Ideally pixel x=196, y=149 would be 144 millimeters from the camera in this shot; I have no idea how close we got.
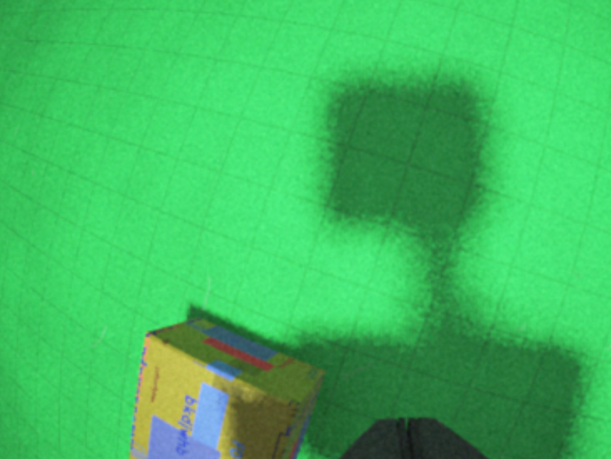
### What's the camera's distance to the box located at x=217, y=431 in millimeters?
95

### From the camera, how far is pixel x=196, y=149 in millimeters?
137

